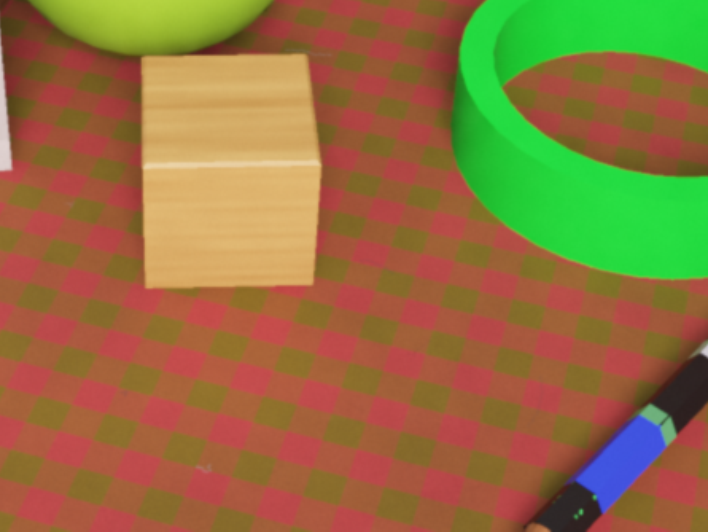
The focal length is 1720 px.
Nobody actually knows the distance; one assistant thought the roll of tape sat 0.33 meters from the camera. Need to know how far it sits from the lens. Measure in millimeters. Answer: 379mm
